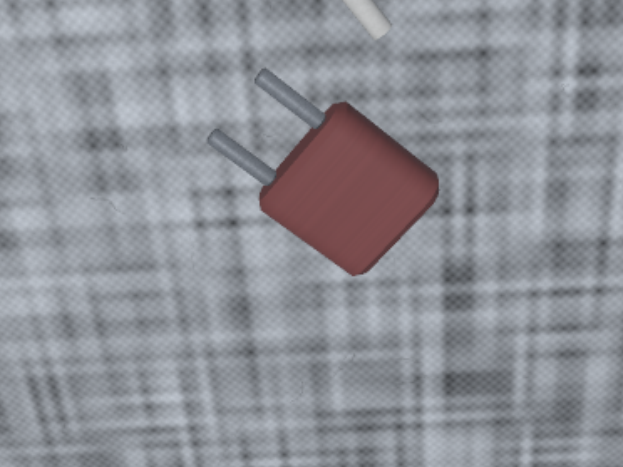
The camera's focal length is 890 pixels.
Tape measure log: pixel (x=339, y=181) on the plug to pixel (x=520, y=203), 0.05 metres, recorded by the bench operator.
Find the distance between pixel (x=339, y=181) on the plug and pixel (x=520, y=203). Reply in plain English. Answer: Using the given value, 0.05 metres.
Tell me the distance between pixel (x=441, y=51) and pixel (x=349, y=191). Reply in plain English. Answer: I get 0.04 metres.
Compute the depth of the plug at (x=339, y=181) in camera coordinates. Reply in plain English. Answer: The camera is 0.21 metres from the plug at (x=339, y=181).
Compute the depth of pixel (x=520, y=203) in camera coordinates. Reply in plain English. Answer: 0.23 metres from the camera.
